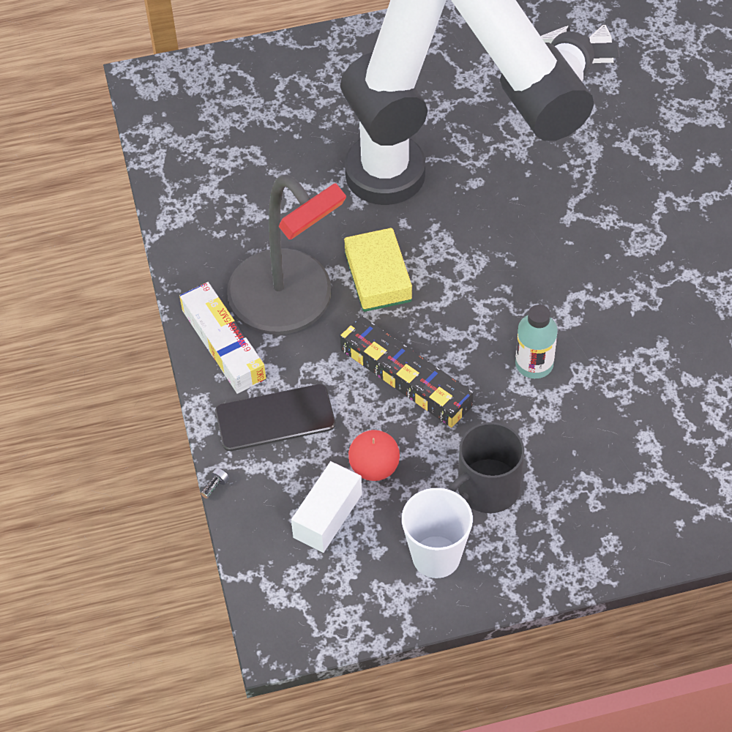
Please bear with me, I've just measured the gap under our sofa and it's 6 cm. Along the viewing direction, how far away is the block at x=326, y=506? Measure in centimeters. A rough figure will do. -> Looks like 222 cm.
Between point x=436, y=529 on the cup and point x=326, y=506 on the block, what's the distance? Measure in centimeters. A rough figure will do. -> Somewhere around 15 cm.
